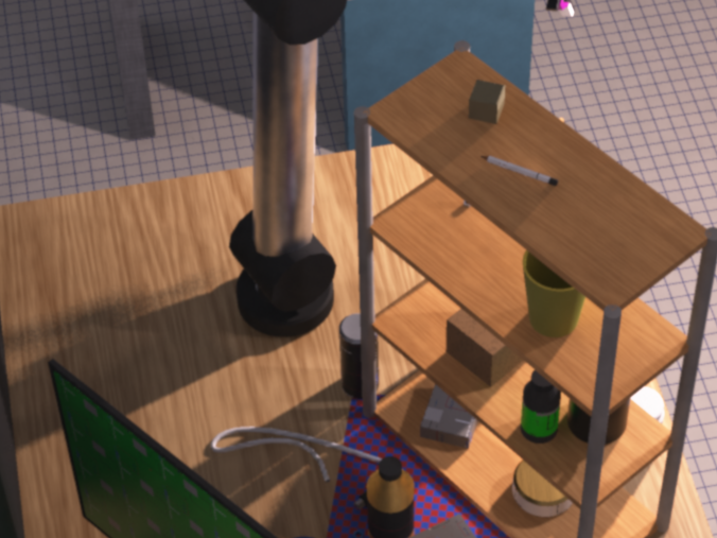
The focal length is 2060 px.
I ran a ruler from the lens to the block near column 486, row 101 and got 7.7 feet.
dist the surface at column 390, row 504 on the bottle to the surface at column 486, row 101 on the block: 1.9 feet.
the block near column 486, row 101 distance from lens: 7.7 feet.
